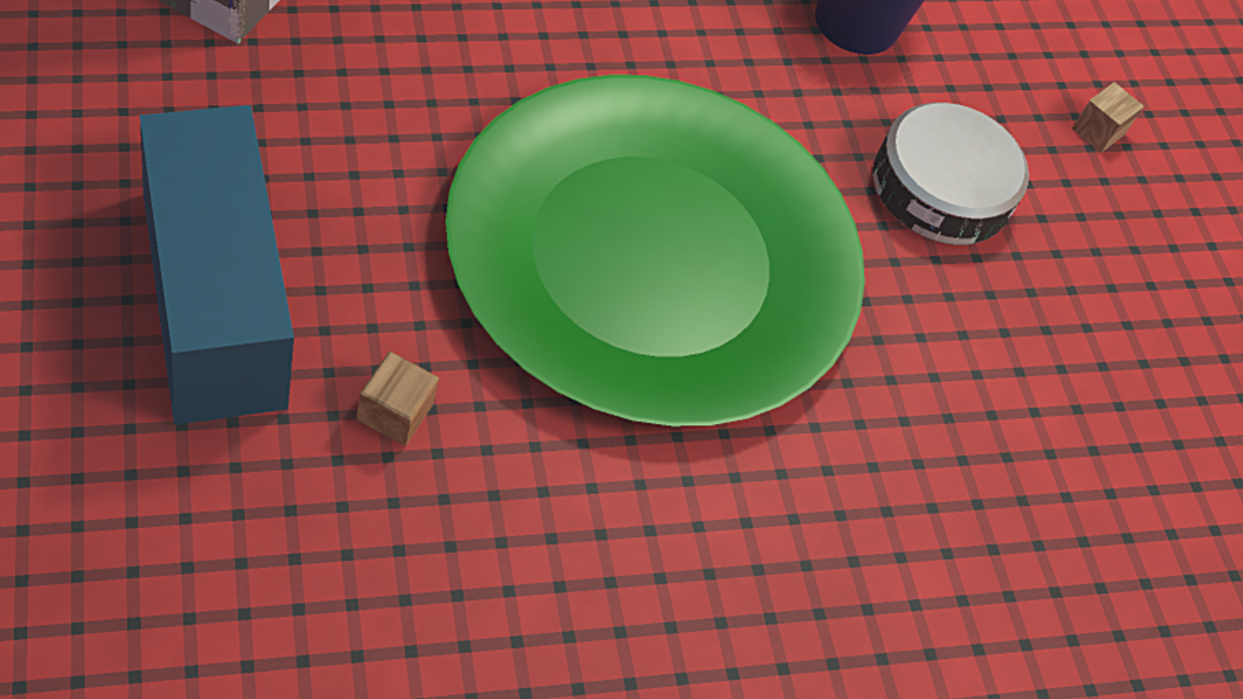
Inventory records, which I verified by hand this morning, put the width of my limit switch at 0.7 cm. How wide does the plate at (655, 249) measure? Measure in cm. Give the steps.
Distance from the camera ≈ 94.1 cm
Endpoints: (450, 189), (859, 310)
Apparent size = √((859 − 450)² + (310 − 189)²) = 427 px
Focal length ≈ 1710 px
True size = distance from the camera × apparent size / focal length = 94.1 × 427 / 1710 = 23.5 cm
